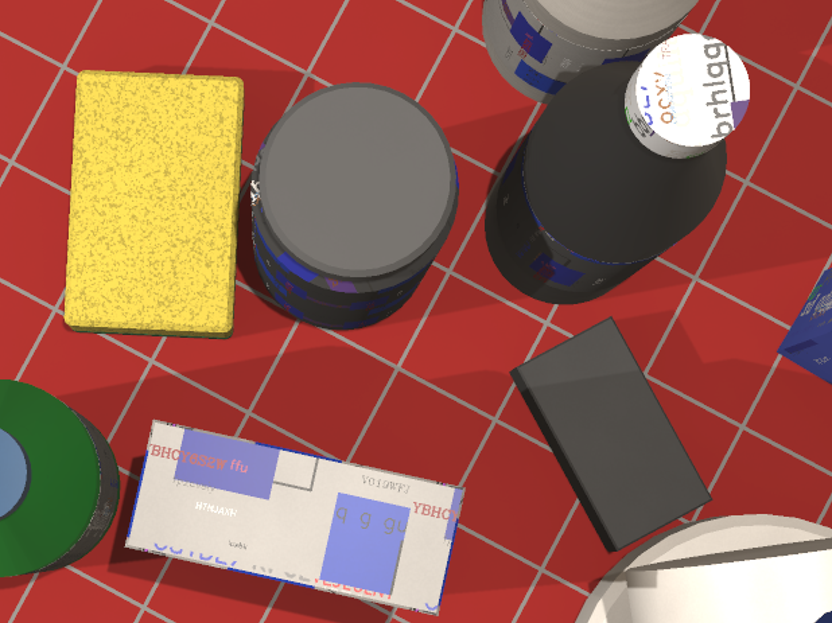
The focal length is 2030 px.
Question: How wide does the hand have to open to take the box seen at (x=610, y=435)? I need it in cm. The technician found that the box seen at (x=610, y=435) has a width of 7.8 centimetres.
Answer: 7.8 centimetres

